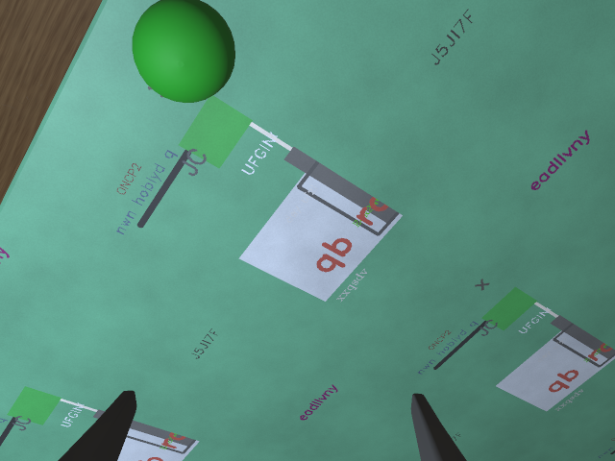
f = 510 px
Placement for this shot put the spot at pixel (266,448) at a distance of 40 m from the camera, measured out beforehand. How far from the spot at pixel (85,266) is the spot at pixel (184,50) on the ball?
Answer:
I get 15.4 centimetres.
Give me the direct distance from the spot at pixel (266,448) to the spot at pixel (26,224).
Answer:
~24.9 centimetres
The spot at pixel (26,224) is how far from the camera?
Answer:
About 27.5 centimetres from the camera.
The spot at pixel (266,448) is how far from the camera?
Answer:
It looks closer to 40.5 centimetres, so I'd double-check that 40 m.
